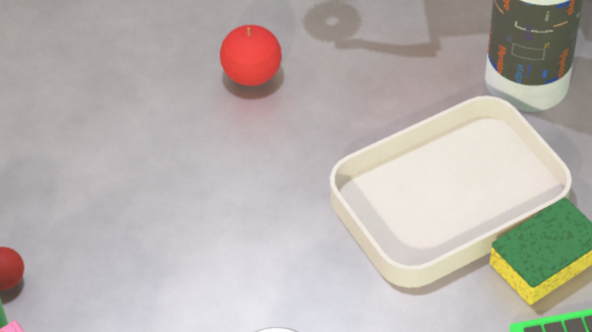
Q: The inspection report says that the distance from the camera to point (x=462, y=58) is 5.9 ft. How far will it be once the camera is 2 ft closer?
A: 3.9 ft
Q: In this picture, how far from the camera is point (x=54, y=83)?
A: Around 5.9 ft
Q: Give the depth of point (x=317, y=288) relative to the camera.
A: Around 5.2 ft
